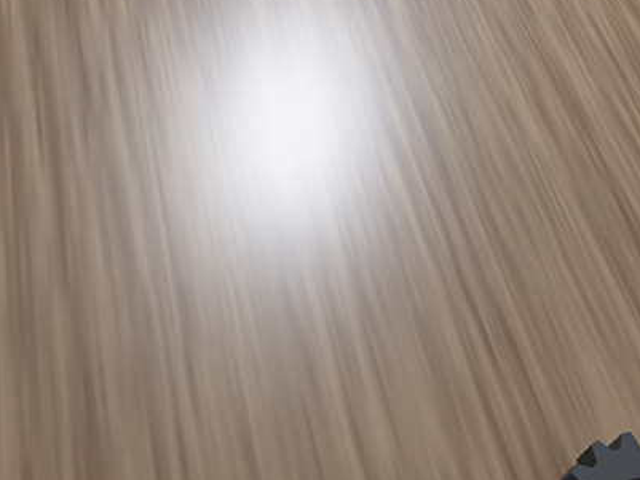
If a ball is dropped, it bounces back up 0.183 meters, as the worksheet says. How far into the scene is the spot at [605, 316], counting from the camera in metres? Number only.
0.213
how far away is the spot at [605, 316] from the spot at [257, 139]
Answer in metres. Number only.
0.102
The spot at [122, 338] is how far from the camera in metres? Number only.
0.191
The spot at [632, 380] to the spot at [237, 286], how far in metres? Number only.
0.099
